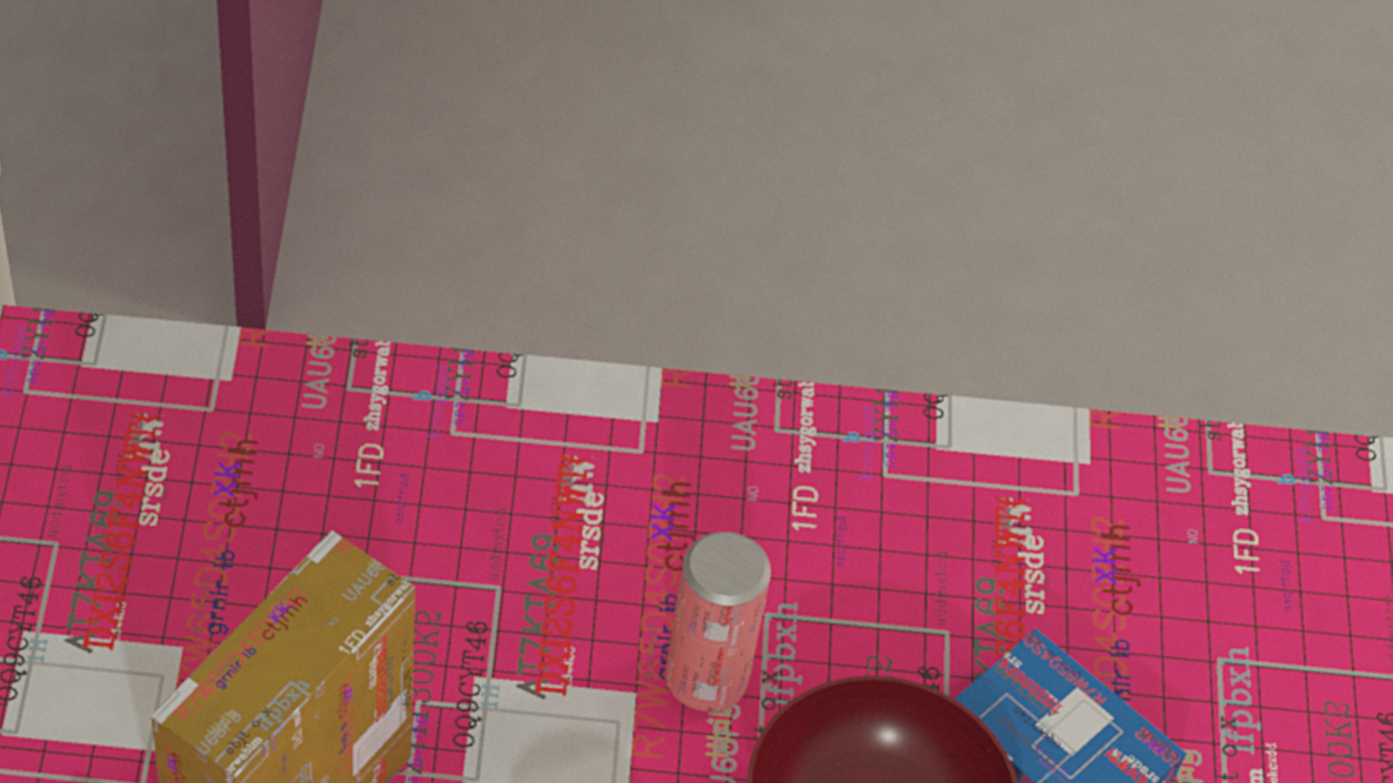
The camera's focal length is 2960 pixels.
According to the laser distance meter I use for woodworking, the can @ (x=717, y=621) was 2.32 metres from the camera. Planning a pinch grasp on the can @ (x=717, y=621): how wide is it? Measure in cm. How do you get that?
Distance = 232.0 cm (your figure)
Edge pixels: (675, 613), (758, 629)
Span in the image = √((758 − 675)² + (629 − 613)²) = 85 px
True span = distance × span in the image / focal length = 232.0 × 85 / 2960 = 6.7 cm
